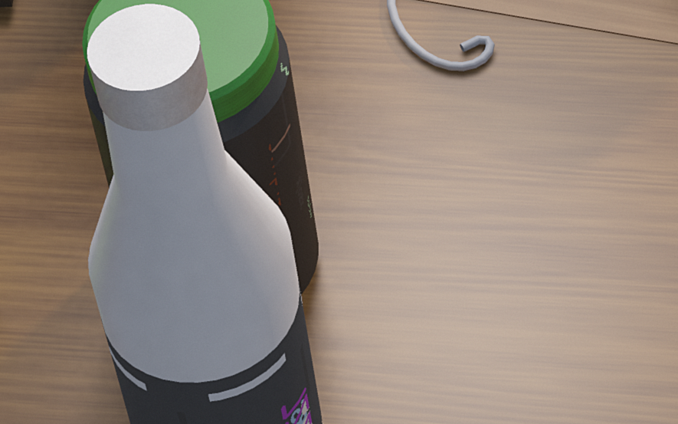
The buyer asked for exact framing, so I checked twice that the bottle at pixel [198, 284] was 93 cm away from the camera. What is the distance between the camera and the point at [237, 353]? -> About 96 cm.
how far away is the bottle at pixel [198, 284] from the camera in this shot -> 93 cm.
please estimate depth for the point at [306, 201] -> About 112 cm.
